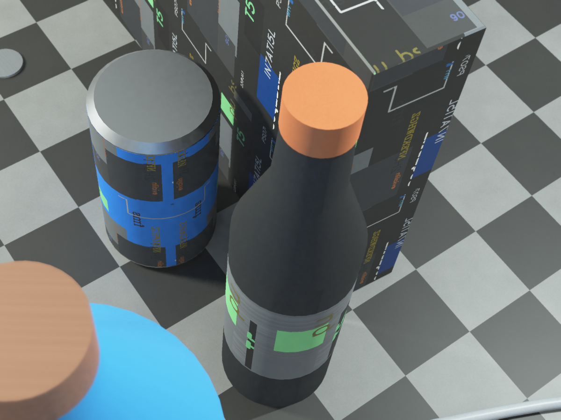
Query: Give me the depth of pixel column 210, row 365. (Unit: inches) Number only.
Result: 20.1
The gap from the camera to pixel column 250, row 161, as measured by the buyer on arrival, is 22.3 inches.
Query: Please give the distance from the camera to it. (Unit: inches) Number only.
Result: 22.3
